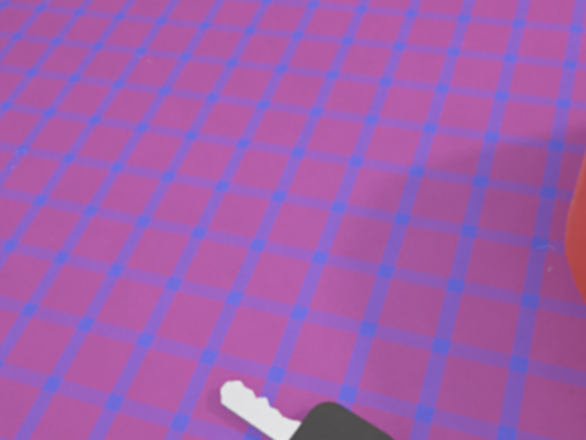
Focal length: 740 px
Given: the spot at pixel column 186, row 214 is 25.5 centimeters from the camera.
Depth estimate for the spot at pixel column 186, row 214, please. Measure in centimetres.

25.5 centimeters

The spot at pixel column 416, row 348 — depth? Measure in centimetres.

21.3 centimeters

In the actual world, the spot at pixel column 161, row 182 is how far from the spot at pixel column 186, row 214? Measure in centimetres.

1.9 centimeters

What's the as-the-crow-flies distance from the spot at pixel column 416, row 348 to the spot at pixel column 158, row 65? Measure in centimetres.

16.7 centimeters

